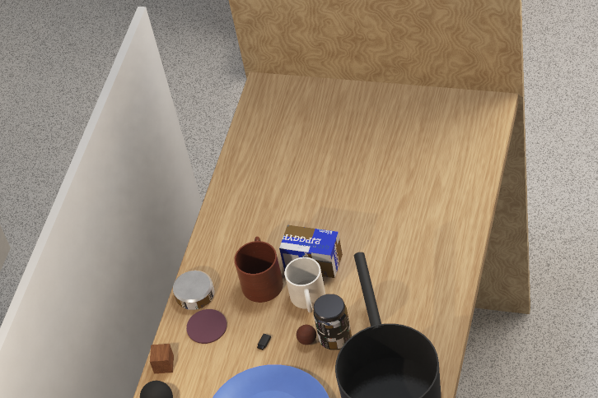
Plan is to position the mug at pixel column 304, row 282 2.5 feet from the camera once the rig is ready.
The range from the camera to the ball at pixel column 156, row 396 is 10.1 feet.
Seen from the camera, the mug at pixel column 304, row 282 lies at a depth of 10.7 feet.
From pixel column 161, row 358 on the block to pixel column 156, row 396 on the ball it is 0.3 feet.
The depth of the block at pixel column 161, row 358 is 10.3 feet.
